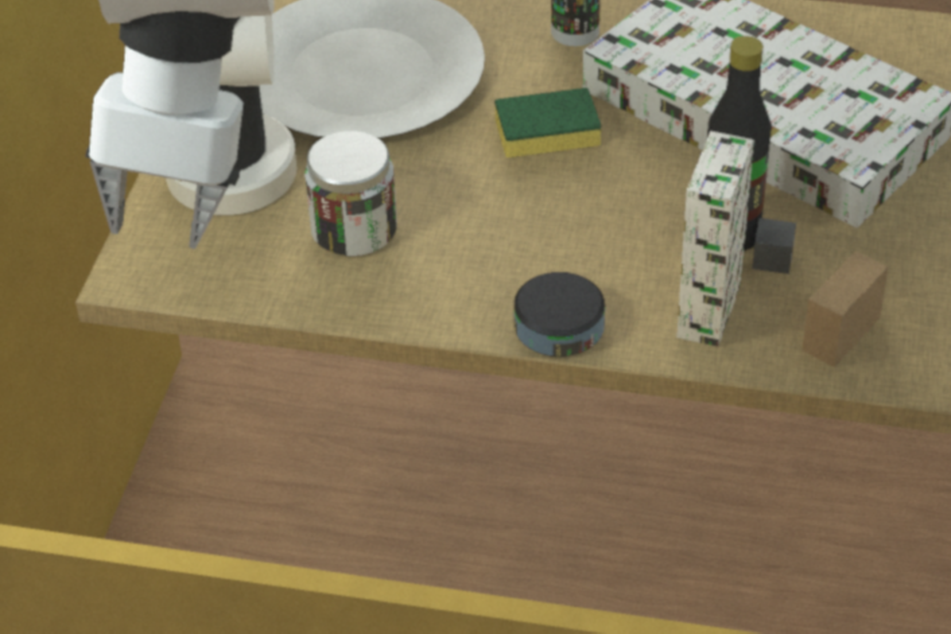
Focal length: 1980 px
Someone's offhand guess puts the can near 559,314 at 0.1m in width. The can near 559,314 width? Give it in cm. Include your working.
Distance from the camera: about 181.9 cm
Endpoints: (513, 314), (604, 314)
Size in pixels = 604 - 513 = 91 px
Real size = distance from the camera * size in pixels / focal length = 181.9 * 91 / 1980 = 8.4 cm
